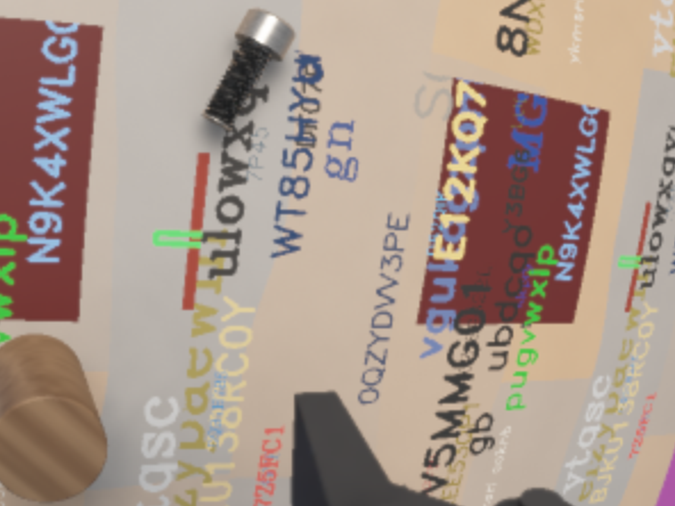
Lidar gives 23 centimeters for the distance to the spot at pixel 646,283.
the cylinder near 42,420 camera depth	12 centimeters
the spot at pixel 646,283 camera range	23 centimeters
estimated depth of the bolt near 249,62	15 centimeters
